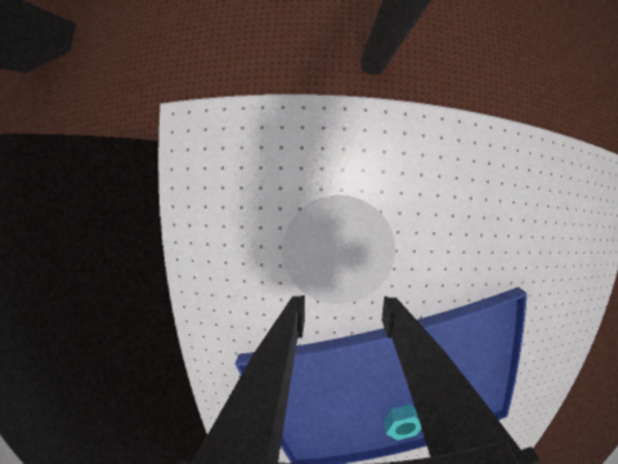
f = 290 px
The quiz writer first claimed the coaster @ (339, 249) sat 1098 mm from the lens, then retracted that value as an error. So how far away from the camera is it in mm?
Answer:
approx. 230 mm
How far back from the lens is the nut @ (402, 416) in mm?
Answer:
approx. 255 mm
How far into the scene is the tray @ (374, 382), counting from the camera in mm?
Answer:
approx. 262 mm
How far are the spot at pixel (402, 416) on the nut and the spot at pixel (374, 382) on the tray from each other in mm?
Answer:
approx. 57 mm
